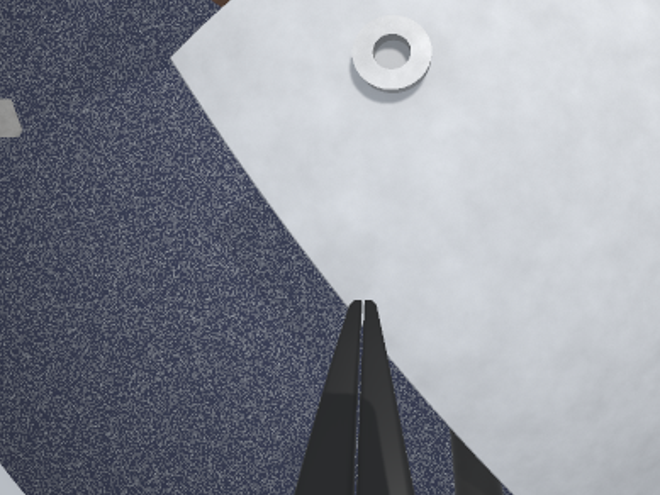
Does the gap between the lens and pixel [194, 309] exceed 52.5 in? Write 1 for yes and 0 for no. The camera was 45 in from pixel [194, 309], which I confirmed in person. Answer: 0
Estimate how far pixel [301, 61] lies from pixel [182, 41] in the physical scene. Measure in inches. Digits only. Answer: 36.7
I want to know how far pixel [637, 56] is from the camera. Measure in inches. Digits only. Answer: 8.1
